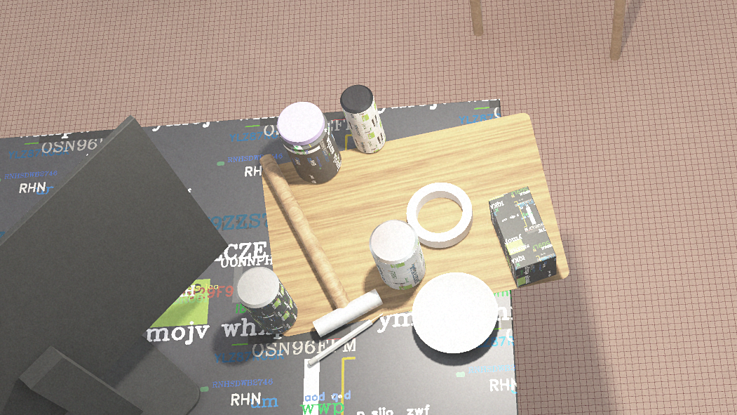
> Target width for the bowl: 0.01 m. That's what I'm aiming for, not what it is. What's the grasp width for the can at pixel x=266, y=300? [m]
0.06 m
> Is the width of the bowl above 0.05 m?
Yes
